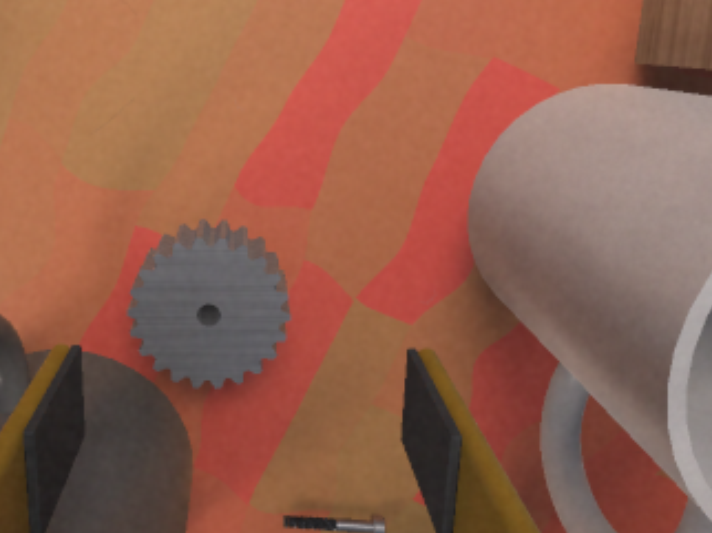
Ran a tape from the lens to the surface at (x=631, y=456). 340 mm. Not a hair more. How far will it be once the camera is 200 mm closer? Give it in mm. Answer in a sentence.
Going by the figure you gave, it's 140 mm.
